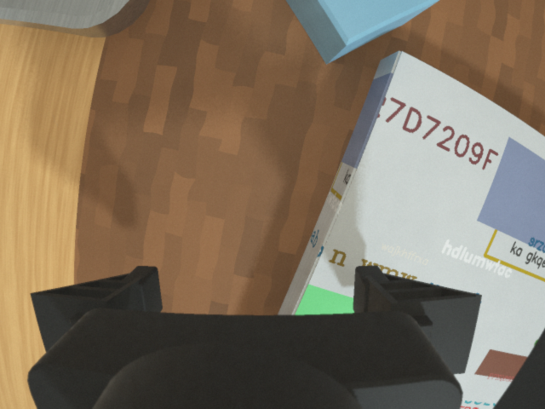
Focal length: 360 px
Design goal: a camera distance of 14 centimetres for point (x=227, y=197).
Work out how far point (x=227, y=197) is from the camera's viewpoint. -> 16.2 centimetres.
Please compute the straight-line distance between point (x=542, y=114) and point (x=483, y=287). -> 10.1 centimetres.
